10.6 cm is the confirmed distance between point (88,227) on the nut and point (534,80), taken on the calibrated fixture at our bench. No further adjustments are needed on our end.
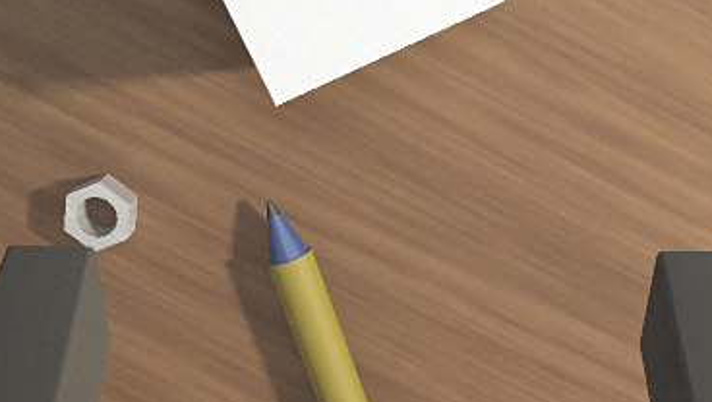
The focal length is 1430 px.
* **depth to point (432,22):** 26.3 cm
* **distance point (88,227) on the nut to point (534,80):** 10.6 cm
